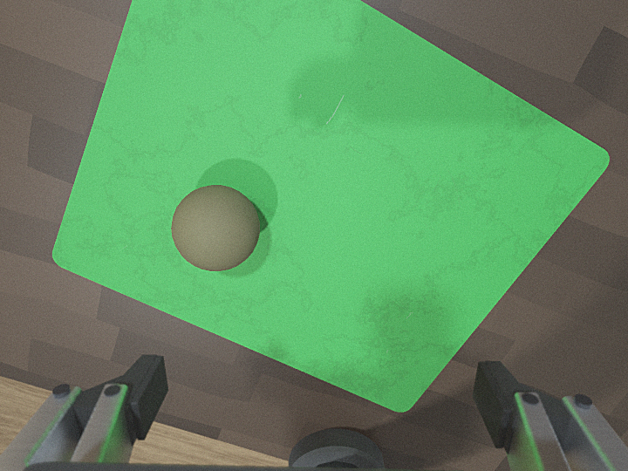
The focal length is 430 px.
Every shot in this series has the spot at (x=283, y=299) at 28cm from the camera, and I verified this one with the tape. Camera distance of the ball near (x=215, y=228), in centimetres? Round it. 21
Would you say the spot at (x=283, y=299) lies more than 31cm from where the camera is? No.
